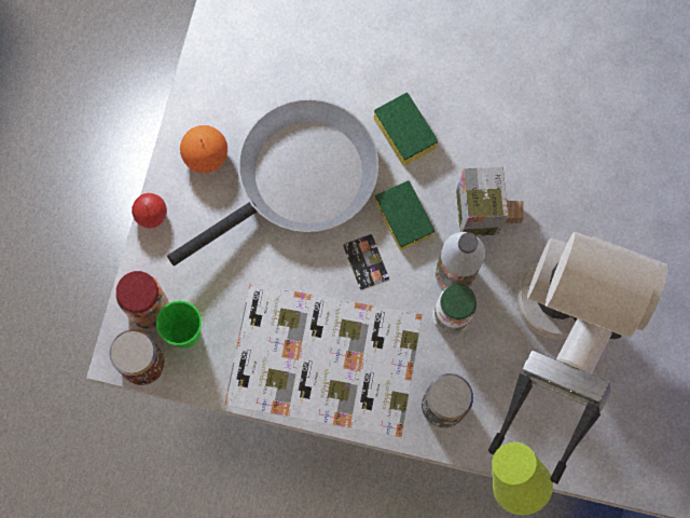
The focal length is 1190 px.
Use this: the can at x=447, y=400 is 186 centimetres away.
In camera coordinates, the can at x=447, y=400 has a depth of 186 centimetres.
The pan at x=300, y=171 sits 206 centimetres from the camera.
